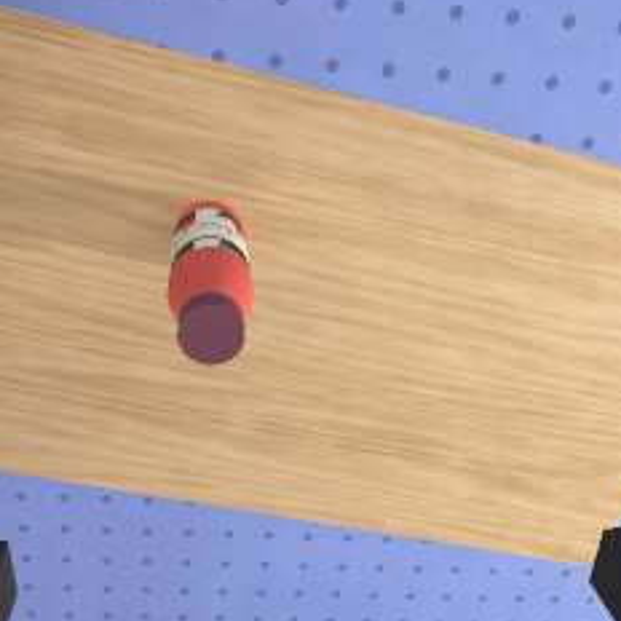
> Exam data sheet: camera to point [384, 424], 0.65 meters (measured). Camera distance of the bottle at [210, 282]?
0.402 meters.
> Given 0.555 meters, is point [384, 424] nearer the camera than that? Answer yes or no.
No.
